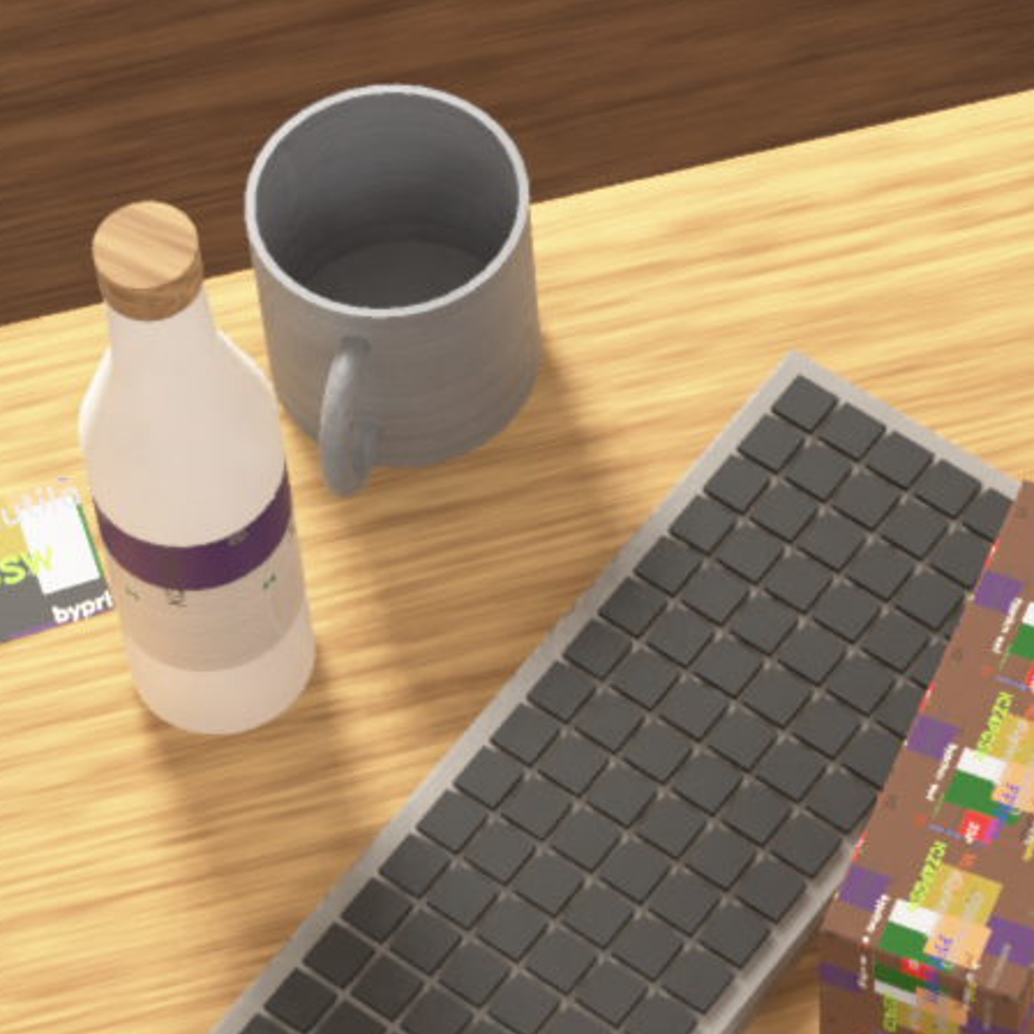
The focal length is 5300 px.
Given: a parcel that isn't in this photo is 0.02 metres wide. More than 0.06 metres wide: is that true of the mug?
Yes.
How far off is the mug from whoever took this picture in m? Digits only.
1.79
